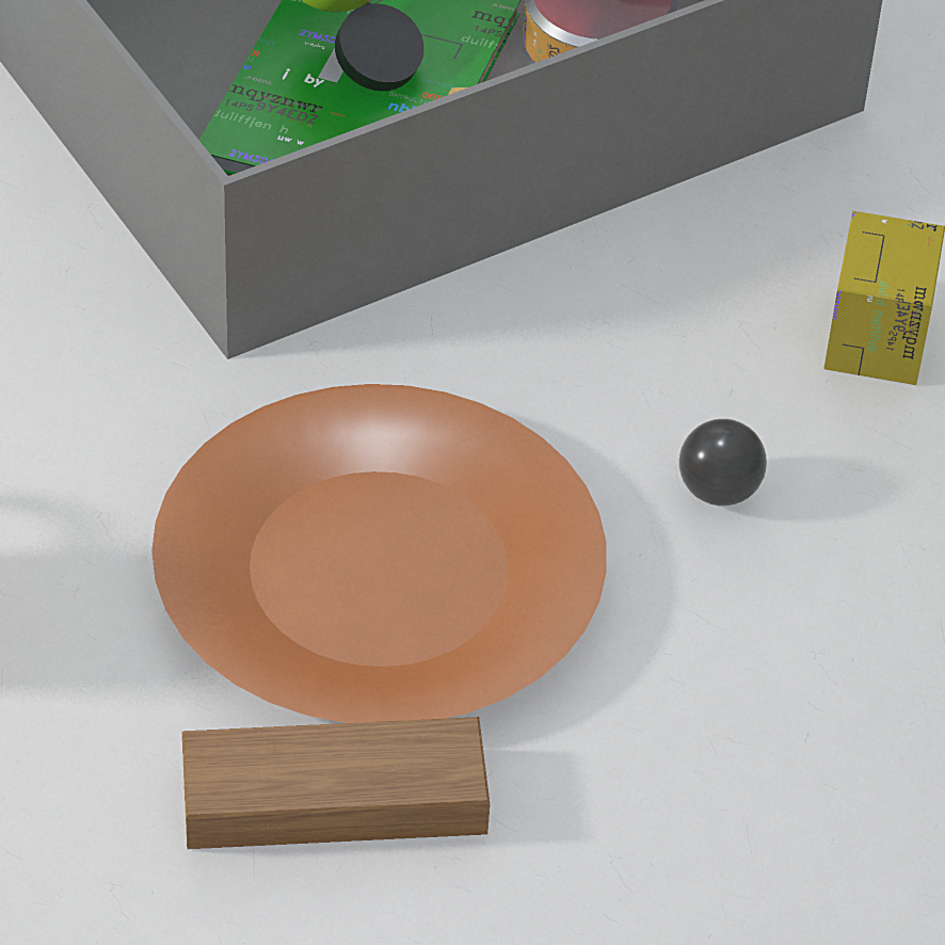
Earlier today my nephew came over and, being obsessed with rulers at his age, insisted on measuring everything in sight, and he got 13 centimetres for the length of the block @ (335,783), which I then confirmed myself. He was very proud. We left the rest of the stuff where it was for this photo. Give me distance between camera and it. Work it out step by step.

True size = 13.0 cm (from the question)
Edges: (185, 790), (485, 775)
Apparent size = √((485 − 185)² + (790 − 775)²) = 300 px
Focal length ≈ 3270 px
Depth = focal length × true size / apparent size = 3270 × 13.0 / 300 = 141.7 cm
